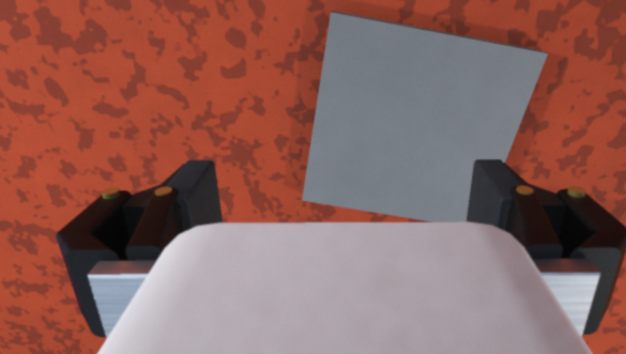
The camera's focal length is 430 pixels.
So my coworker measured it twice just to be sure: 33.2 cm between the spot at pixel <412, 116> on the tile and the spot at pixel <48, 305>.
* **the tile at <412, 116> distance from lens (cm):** 25.5
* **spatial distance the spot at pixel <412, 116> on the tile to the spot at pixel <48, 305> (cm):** 33.2
